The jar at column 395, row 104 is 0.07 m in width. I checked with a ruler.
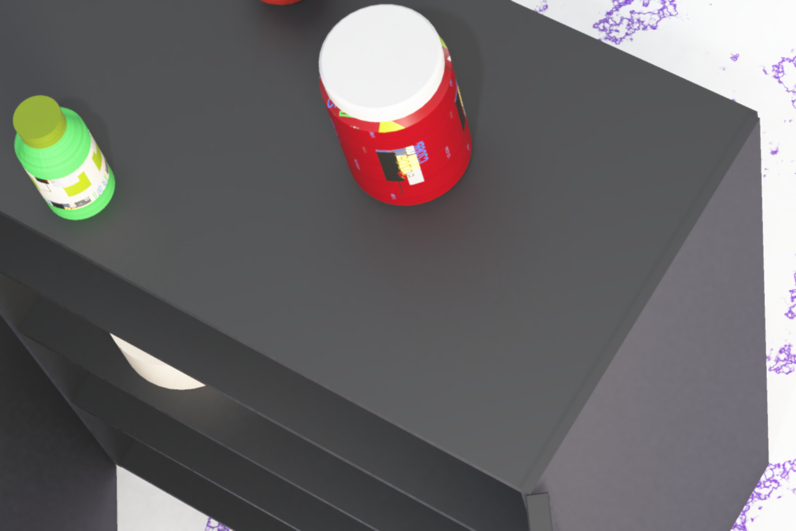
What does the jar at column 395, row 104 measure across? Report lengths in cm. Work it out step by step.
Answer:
Actual size = 7.0 cm (as stated)
There's nothing to calculate: the width is 7.0 cm.
